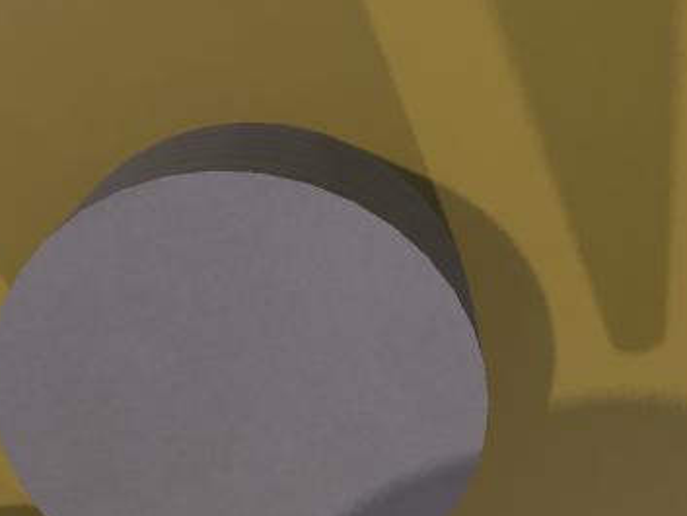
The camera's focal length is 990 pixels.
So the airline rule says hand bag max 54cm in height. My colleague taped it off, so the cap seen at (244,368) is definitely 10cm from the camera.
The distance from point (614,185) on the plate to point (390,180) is 3cm.
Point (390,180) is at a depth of 11cm.
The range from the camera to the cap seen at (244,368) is 10cm.
